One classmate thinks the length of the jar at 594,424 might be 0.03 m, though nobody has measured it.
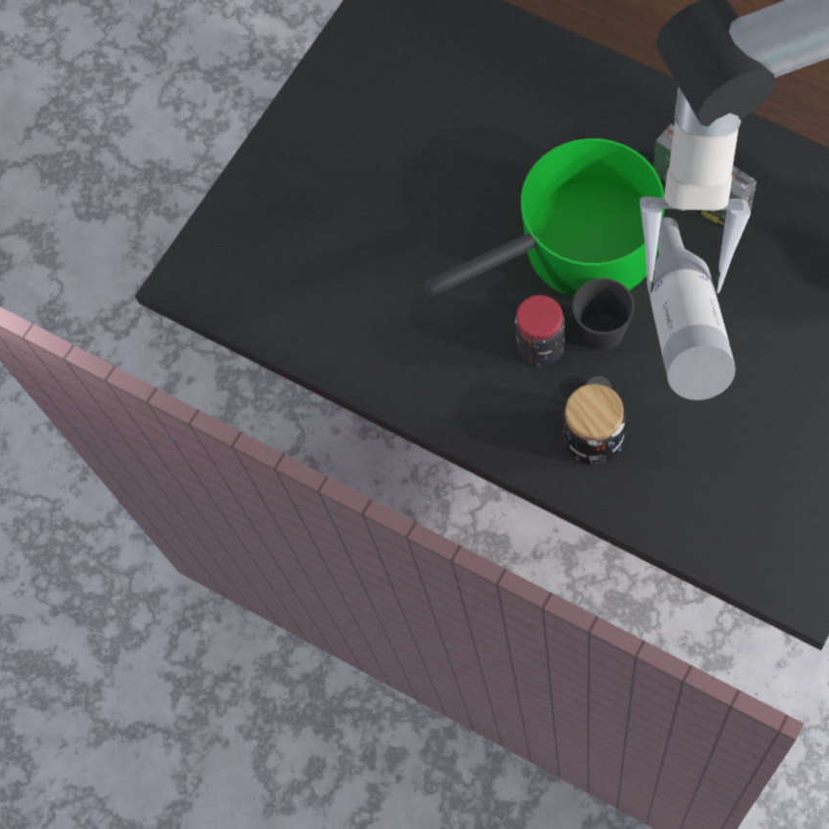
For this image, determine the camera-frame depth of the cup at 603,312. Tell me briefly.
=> The depth is 2.32 m.
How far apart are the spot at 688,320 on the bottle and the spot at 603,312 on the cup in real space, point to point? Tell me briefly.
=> My estimate is 0.51 m.
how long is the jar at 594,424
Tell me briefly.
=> Looks like 0.11 m.
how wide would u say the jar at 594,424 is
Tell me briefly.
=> I'd estimate 0.08 m.
